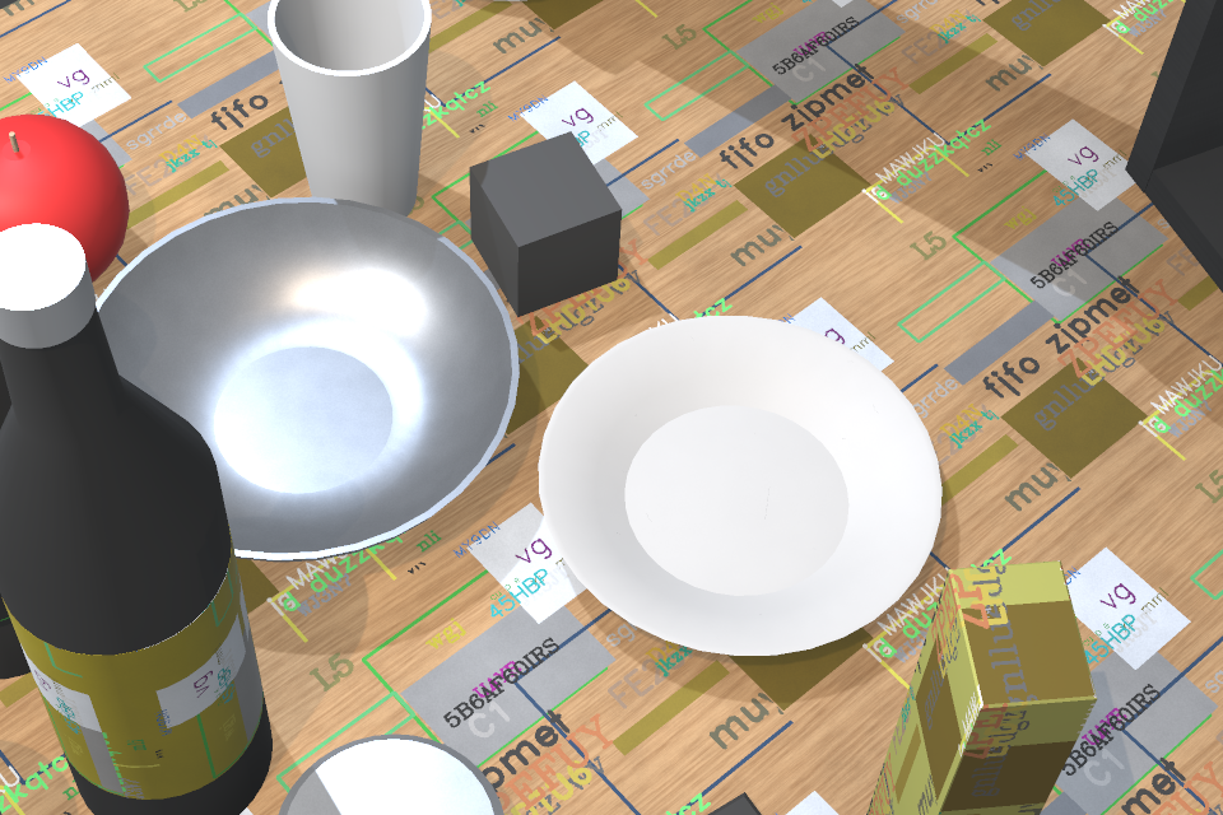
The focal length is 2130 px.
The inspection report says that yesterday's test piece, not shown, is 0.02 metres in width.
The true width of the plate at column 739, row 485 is 0.17 metres.
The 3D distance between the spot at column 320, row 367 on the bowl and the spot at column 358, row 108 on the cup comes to 0.11 metres.
